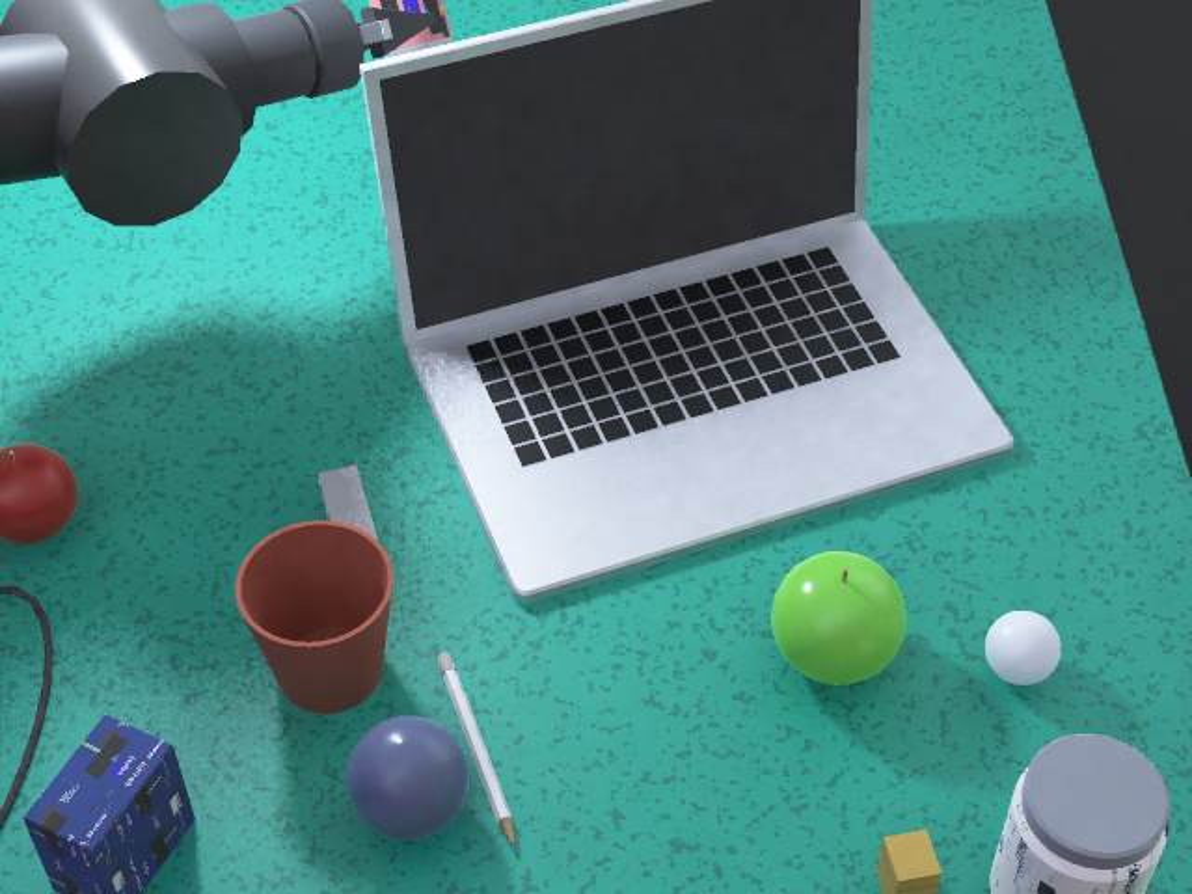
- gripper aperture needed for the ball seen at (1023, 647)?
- 4 cm
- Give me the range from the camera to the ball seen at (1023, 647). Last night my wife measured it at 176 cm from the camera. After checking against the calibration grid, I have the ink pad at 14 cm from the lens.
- 176 cm
